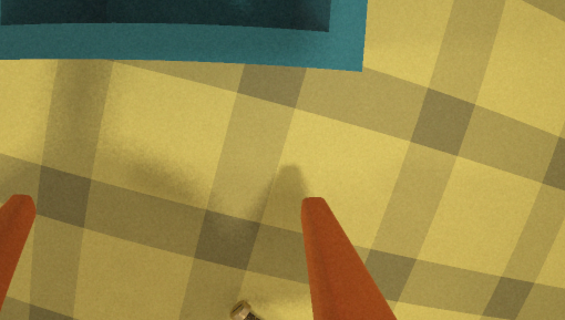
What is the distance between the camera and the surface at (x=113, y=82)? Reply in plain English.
It's roughly 0.132 meters from the lens.

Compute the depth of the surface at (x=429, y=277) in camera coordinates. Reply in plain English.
Roughly 0.157 meters from the viewpoint.

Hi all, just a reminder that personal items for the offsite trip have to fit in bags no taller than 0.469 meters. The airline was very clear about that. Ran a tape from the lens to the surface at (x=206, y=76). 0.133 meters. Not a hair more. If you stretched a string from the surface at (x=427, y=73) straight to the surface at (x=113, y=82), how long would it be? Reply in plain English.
It comes to 0.093 meters.

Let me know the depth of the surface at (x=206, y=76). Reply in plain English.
The camera is 0.133 meters from the surface at (x=206, y=76).

